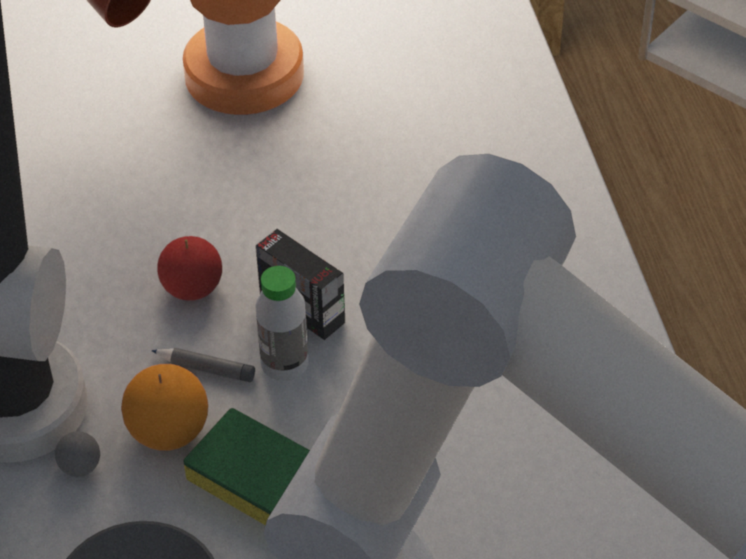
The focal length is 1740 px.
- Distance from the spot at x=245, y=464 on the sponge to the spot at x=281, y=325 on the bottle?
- 0.13 metres
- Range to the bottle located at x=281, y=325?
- 1.54 metres
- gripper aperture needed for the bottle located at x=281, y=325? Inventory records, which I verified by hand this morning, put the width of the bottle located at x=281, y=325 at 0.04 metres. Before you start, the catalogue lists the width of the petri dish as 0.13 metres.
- 0.04 metres
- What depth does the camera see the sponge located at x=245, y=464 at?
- 1.4 metres
